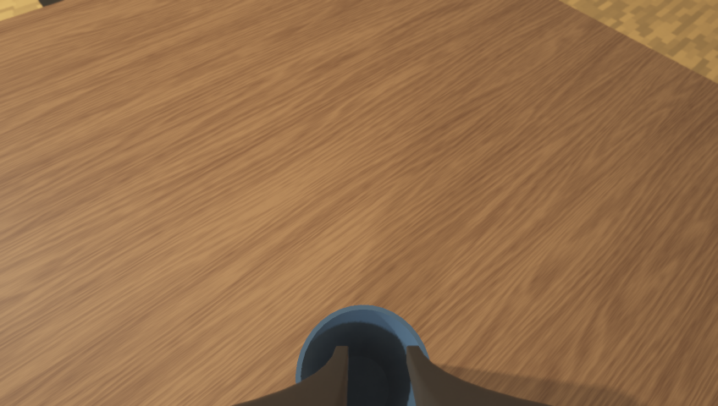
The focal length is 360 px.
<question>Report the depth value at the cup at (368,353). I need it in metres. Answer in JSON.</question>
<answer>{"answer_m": 0.303}</answer>
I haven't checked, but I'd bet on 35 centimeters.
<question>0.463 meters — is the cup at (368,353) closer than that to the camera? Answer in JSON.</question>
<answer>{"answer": true}</answer>
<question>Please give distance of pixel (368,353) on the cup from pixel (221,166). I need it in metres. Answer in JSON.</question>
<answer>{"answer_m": 0.263}</answer>
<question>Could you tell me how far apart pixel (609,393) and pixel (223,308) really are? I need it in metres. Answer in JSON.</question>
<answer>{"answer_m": 0.343}</answer>
